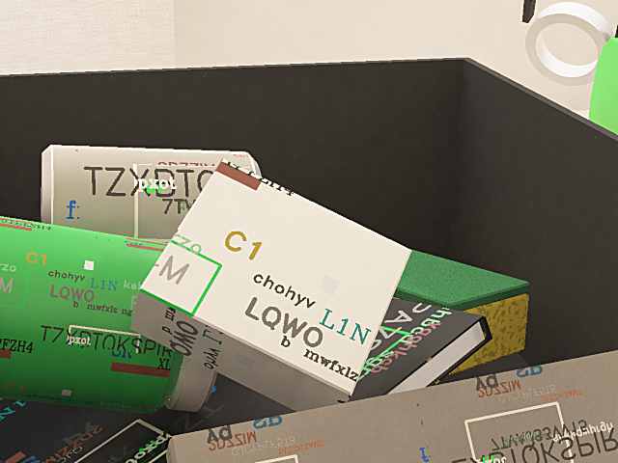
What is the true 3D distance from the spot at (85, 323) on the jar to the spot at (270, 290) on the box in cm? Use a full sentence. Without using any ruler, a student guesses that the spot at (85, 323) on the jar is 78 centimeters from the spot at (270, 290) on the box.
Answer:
Taking depth into account, the spot at (85, 323) on the jar and the spot at (270, 290) on the box are 7.2 centimeters apart.
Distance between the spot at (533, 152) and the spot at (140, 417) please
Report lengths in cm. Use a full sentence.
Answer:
The distance from the spot at (533, 152) to the spot at (140, 417) is 29.2 centimeters.
